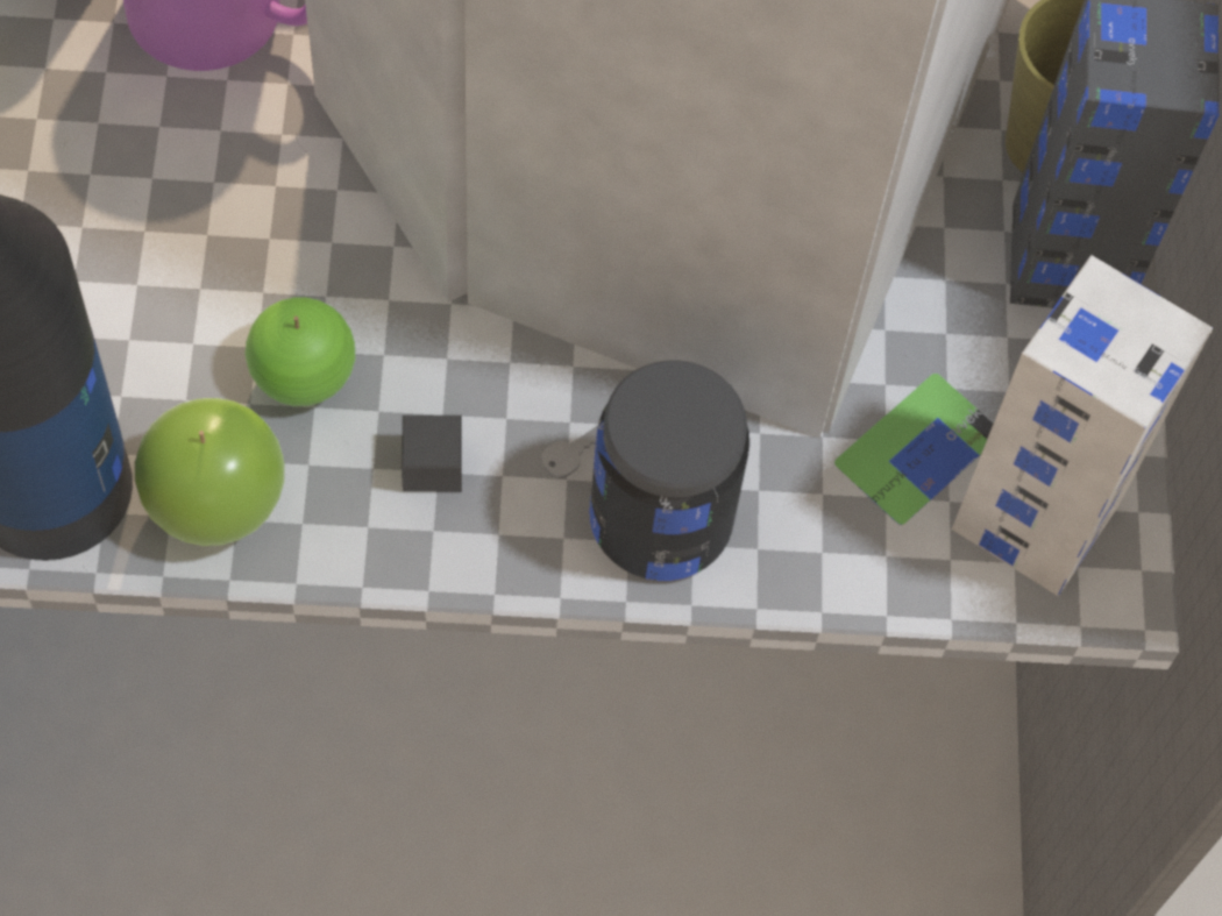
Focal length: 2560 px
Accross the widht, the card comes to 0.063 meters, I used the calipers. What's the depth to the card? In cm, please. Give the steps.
Real size = 6.3 cm (your figure)
Edges: (886, 414), (949, 483)
Size in the image = √((949 - 886)² + (483 - 414)²) = 93 px
Depth = focal length · real size / size in the image = 2560 · 6.3 / 93 = 173.4 cm
